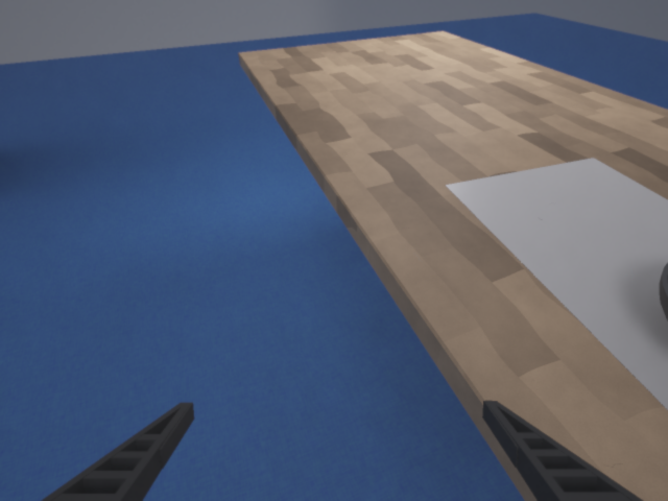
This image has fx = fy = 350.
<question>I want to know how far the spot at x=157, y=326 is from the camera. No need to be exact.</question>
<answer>Around 110 cm.</answer>
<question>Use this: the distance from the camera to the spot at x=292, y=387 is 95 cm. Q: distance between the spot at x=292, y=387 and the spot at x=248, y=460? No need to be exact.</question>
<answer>Around 20 cm.</answer>
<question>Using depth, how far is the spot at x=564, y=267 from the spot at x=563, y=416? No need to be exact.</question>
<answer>Around 14 cm.</answer>
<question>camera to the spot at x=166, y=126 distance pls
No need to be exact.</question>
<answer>Around 222 cm.</answer>
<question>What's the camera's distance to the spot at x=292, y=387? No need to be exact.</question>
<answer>95 cm.</answer>
